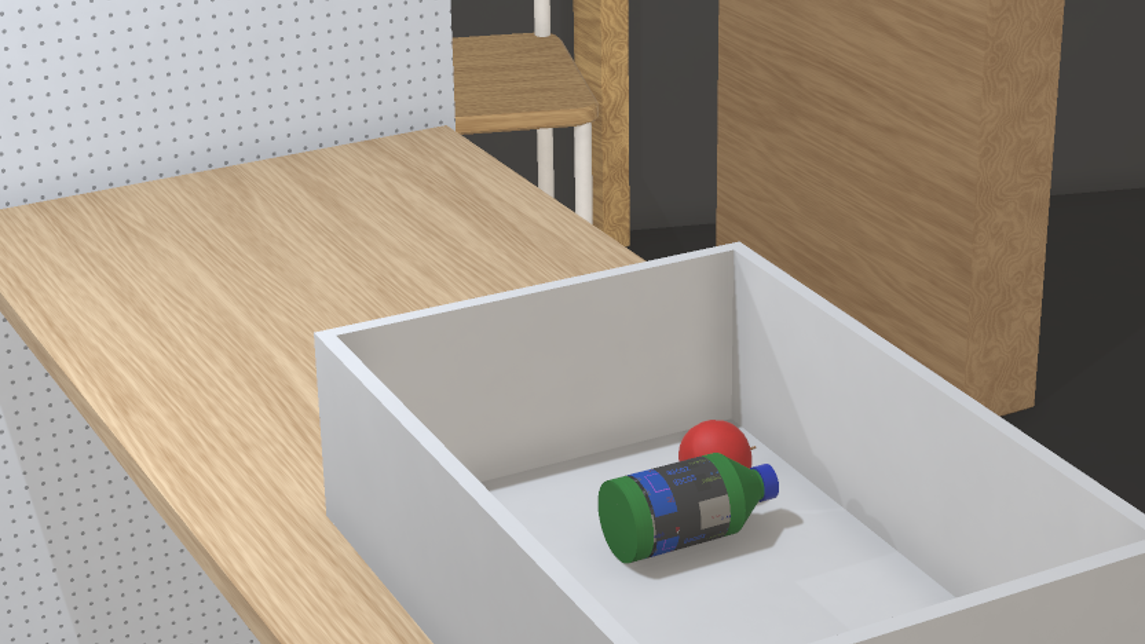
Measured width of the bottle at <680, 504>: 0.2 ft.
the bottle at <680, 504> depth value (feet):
5.4
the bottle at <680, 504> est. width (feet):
0.2
